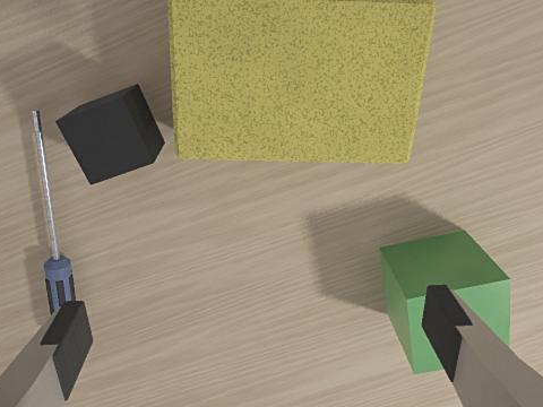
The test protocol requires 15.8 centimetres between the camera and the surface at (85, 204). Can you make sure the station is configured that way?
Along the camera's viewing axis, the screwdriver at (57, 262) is 23.7 centimetres out.
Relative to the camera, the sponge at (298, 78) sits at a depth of 18 centimetres.
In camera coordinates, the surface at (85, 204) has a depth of 23.6 centimetres.
